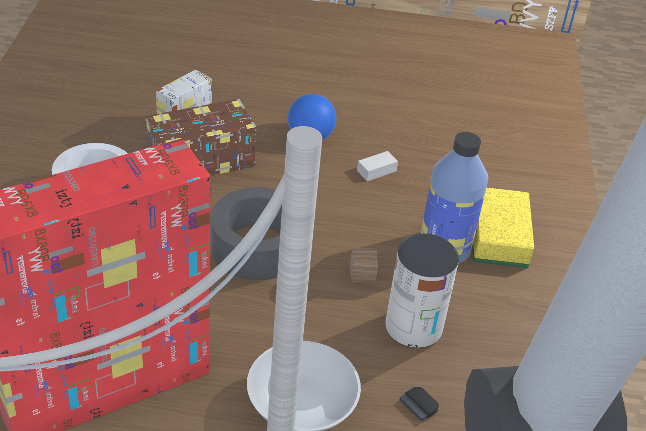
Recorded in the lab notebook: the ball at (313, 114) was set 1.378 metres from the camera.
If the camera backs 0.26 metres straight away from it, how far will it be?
1.638 metres
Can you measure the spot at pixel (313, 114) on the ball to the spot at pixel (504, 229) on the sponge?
About 0.302 metres
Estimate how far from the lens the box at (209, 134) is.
About 1.311 metres
